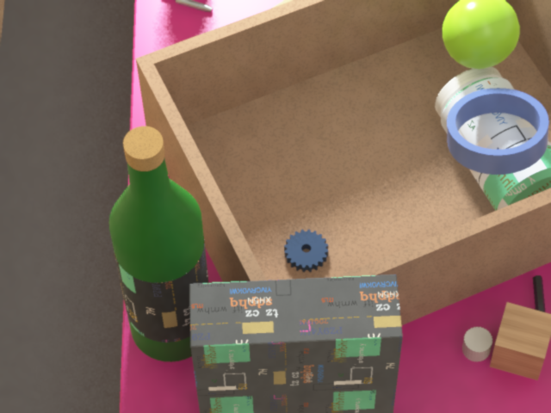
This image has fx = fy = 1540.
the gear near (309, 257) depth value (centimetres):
143.8
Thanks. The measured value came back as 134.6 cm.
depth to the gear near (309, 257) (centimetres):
134.6
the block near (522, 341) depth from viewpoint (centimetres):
126.7
